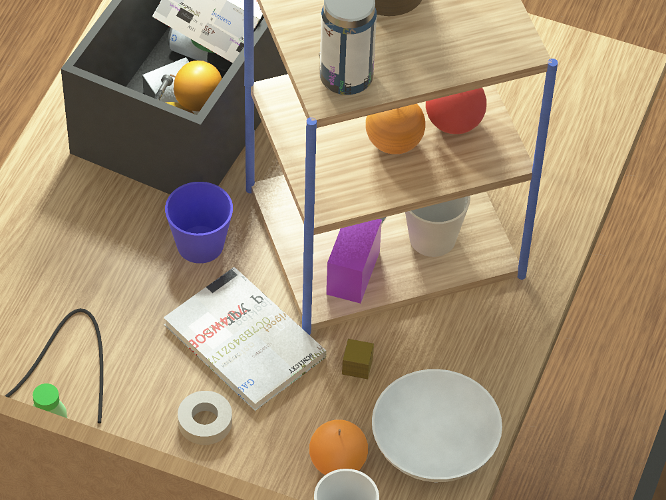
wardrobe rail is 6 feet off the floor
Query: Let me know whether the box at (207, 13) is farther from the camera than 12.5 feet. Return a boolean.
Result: False
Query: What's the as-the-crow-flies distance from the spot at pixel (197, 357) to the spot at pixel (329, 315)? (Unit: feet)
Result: 0.6
